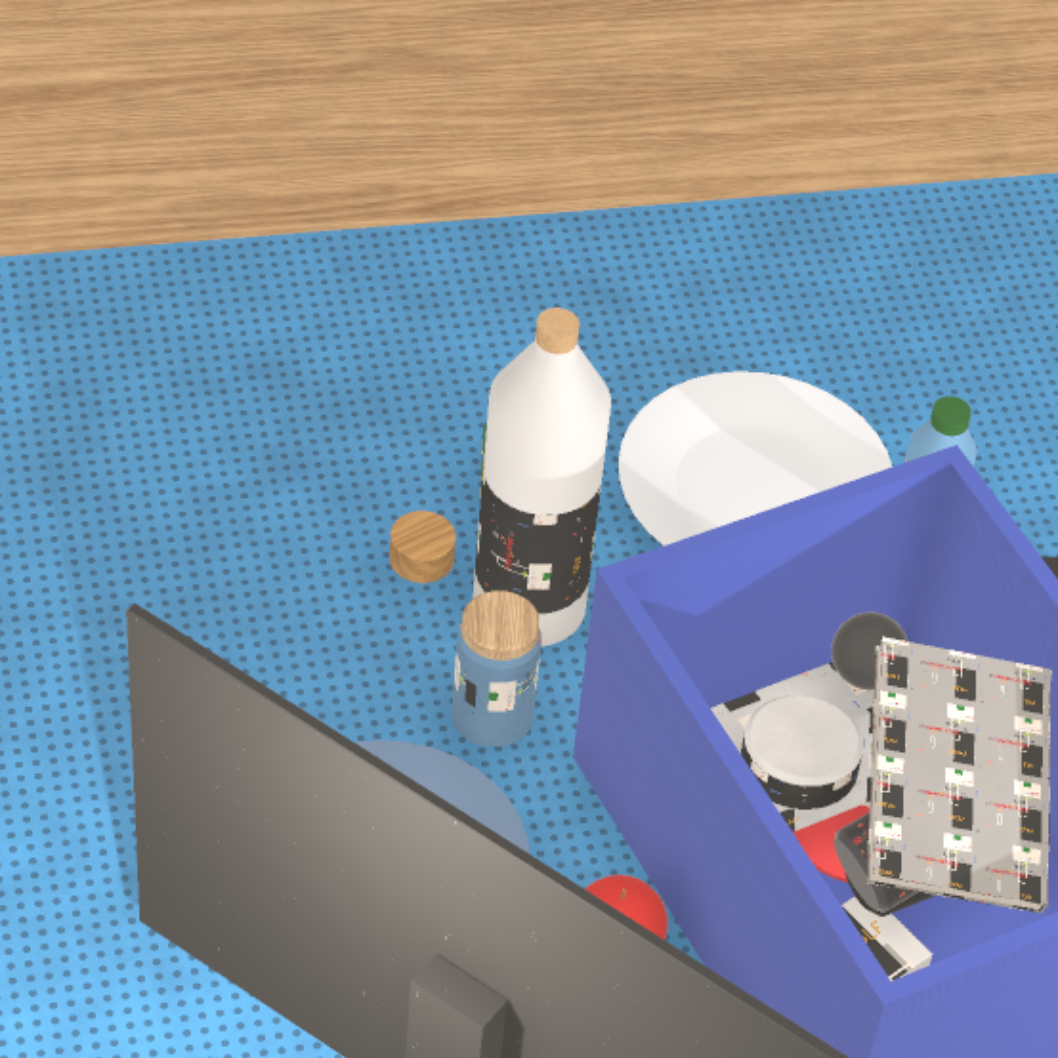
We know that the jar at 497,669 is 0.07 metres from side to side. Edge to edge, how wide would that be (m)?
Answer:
0.07 metres
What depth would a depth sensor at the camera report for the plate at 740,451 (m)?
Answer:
3.17 metres
